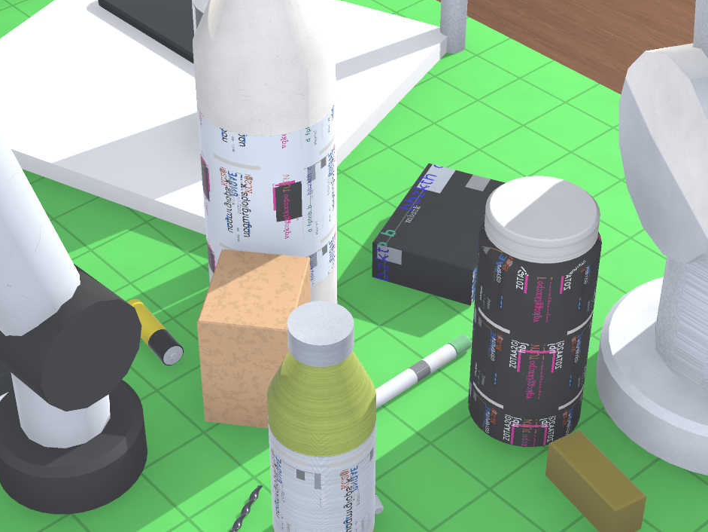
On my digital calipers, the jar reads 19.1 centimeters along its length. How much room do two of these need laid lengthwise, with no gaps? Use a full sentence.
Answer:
Going by the figure you gave, it's 38.2 centimeters.
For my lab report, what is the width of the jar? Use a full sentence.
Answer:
The span of the jar from edge to edge is 7.7 centimeters.
